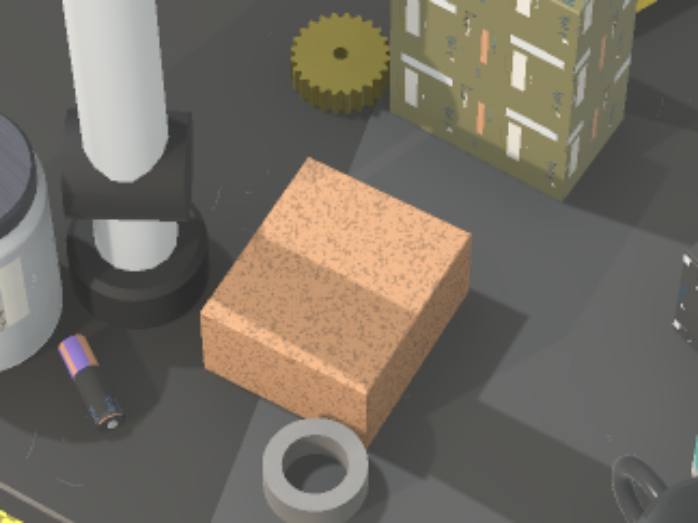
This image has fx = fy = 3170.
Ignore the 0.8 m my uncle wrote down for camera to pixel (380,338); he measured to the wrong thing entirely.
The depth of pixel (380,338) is 1.5 m.
